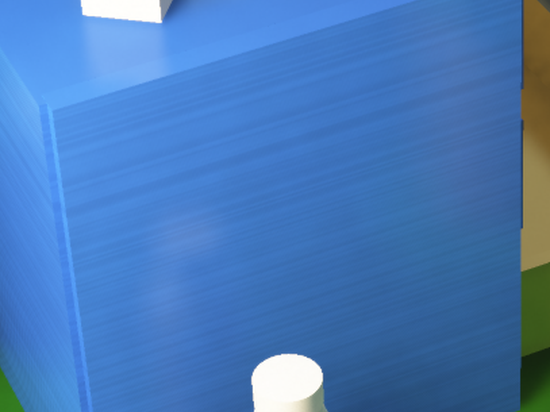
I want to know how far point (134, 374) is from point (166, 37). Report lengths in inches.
~6 inches

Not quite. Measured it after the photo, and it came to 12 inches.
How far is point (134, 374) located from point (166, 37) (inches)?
12 inches

